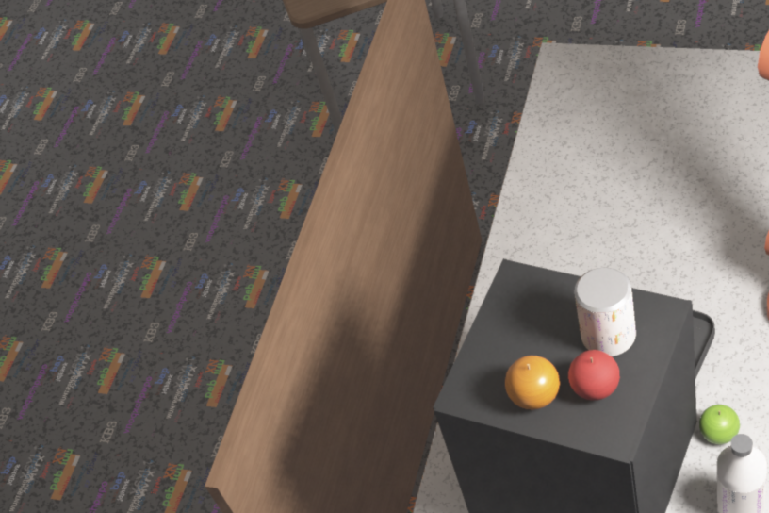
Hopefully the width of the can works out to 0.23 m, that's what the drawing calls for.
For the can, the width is 0.07 m.
